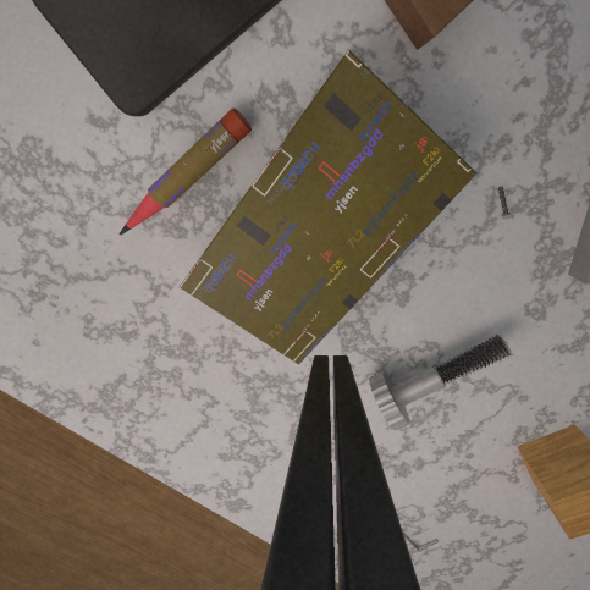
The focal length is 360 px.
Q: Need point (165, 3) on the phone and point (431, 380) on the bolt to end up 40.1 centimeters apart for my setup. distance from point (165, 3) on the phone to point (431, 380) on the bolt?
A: 25.6 centimeters
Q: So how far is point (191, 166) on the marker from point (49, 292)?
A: 13.6 centimeters
